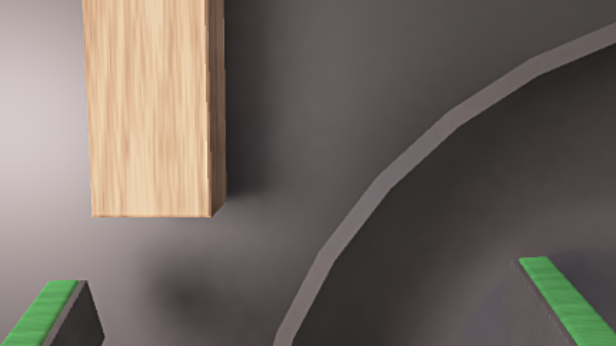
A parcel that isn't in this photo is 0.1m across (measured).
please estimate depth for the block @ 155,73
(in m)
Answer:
About 0.1m
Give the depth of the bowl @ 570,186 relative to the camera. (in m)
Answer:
About 0.12m
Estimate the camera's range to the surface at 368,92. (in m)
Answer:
About 0.13m
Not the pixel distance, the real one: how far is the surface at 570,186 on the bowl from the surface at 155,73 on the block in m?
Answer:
About 0.1m
